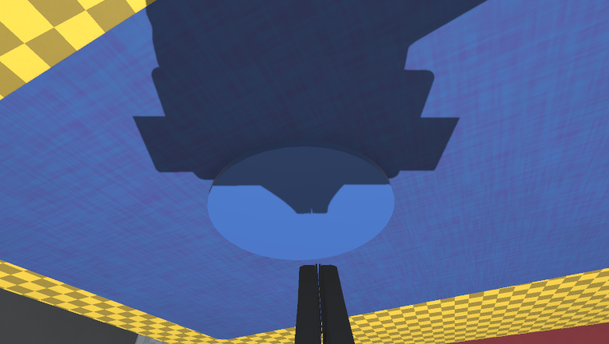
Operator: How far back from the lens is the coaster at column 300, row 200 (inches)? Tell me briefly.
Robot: Approximately 5.4 inches.
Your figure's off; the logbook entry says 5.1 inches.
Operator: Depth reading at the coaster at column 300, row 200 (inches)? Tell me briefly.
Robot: The camera is 5.1 inches from the coaster at column 300, row 200.
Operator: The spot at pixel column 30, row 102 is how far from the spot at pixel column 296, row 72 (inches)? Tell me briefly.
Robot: Straight line: 3.5 inches.
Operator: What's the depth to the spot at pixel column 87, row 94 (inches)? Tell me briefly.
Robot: 3.7 inches.
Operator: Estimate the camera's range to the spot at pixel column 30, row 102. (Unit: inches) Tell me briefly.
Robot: The camera is 3.7 inches from the spot at pixel column 30, row 102.
